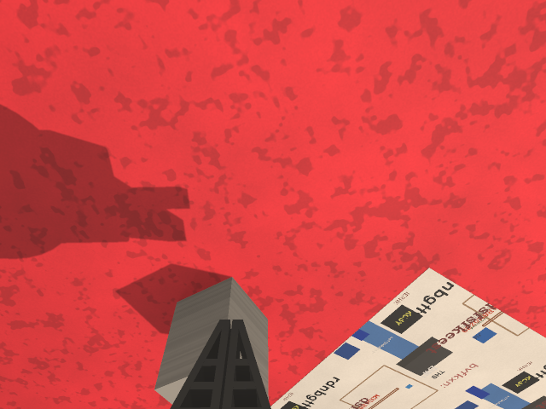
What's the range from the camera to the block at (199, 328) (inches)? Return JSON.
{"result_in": 6.7}

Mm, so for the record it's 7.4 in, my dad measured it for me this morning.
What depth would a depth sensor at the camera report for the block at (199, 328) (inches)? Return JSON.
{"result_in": 7.4}

